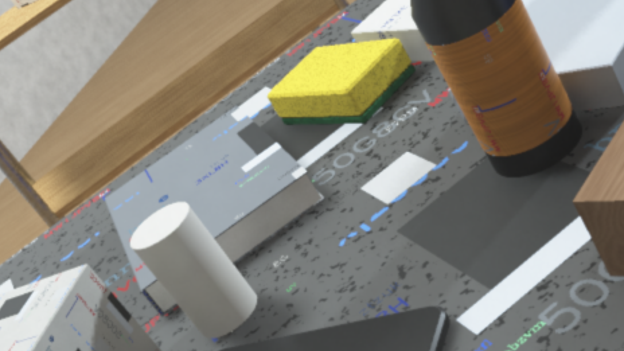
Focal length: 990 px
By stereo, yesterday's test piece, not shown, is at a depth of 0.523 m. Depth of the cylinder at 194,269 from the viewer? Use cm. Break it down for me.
Physical span ≈ 7.7 cm
Edge pixels: (151, 215), (238, 324)
Span in the image = √((238 - 151)² + (324 - 215)²) = 139 px
Distance from the camera = focal length · physical span / span in the image = 990 · 7.7 / 139 = 54.8 cm
